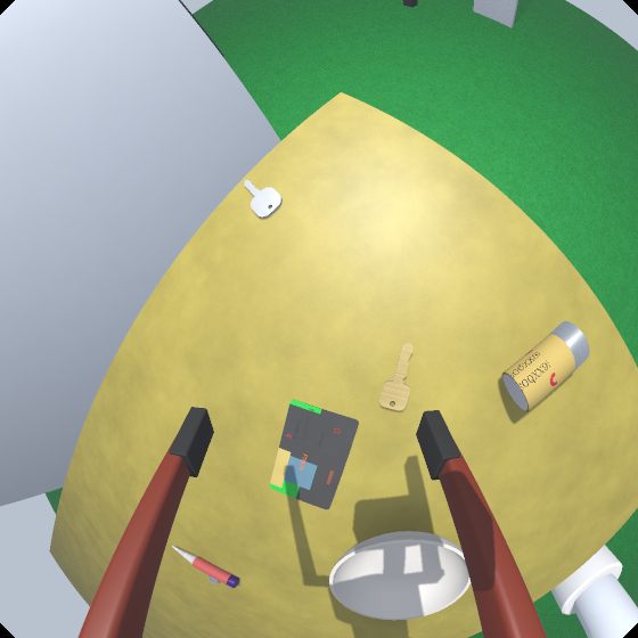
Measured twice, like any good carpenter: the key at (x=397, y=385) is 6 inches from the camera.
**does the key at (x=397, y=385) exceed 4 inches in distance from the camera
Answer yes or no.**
Yes

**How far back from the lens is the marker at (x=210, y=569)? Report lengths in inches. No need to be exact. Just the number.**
7

